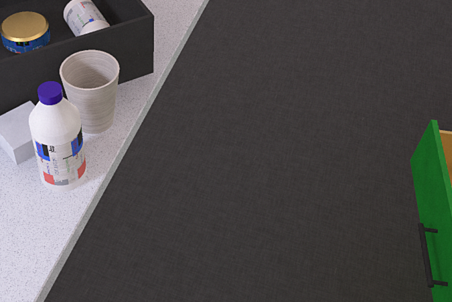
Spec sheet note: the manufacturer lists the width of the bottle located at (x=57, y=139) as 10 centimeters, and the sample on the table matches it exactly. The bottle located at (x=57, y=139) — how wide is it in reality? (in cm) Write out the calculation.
Real size = 10.0 cm (as stated)
There's nothing to calculate: the width is 10.0 cm.
